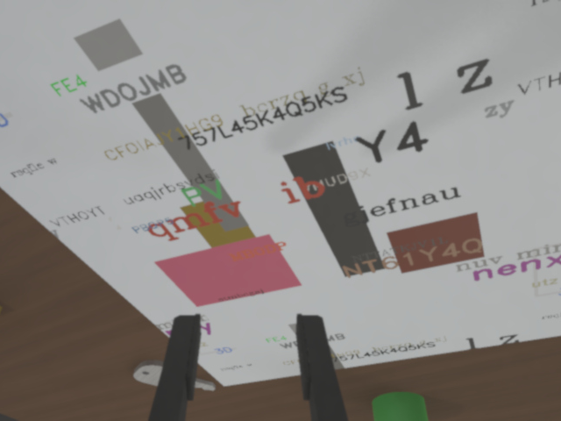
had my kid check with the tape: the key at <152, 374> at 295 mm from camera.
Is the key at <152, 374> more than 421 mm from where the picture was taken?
No.

